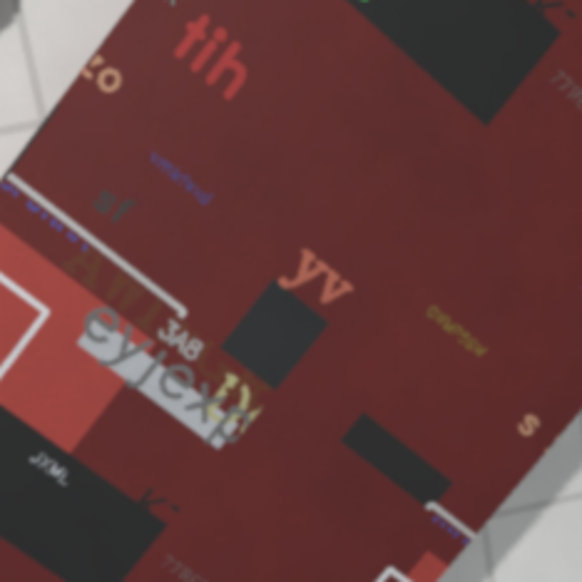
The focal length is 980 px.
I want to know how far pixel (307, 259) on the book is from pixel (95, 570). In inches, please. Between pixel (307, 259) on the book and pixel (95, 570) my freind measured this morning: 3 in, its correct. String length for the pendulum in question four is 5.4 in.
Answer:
3
